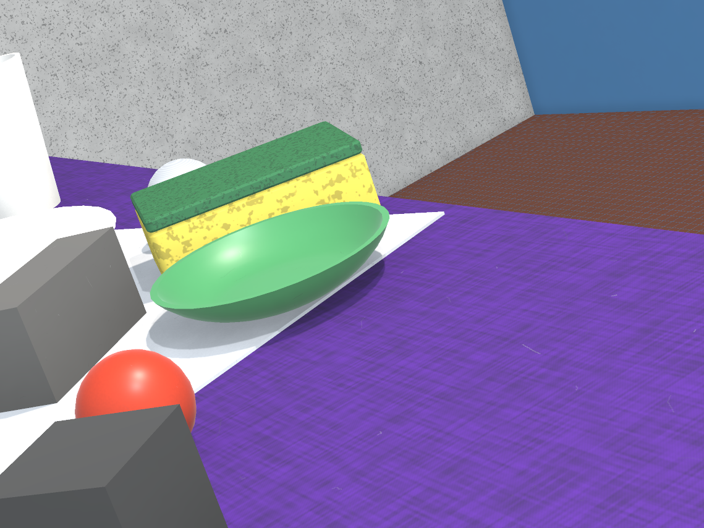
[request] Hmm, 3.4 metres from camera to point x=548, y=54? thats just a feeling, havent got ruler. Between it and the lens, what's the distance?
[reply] about 4.388 metres
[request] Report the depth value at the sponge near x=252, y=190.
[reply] about 0.636 metres
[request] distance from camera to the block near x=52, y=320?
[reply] about 0.562 metres
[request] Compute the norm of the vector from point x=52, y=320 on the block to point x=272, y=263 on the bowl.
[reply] about 0.106 metres
